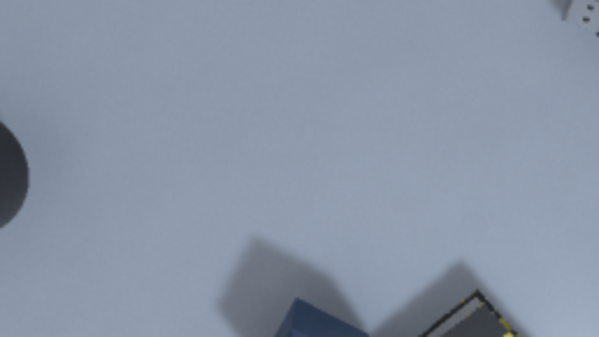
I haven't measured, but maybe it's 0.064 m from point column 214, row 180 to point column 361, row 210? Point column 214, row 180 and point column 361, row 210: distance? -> 0.047 m
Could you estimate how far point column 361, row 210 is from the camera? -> 0.259 m
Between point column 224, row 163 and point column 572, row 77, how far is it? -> 0.109 m
